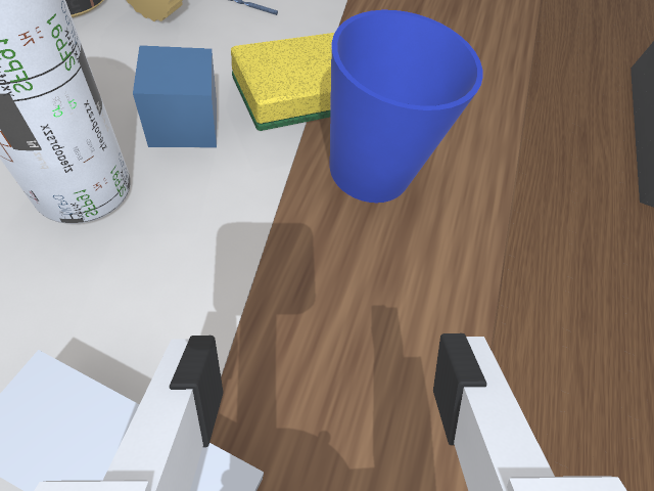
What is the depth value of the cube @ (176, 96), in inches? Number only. 9.9
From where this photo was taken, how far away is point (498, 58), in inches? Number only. 15.4
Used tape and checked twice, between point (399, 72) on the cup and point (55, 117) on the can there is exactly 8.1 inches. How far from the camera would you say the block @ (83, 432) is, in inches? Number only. 7
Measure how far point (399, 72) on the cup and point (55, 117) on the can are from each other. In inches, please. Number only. 8.1
